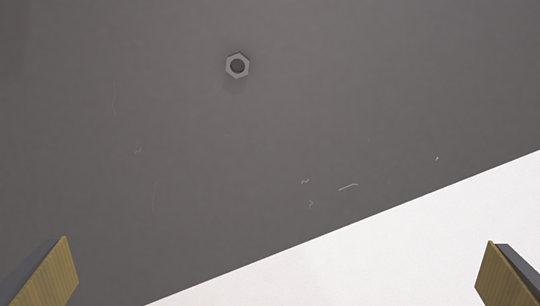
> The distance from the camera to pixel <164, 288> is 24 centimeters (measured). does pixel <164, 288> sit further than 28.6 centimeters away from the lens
No.
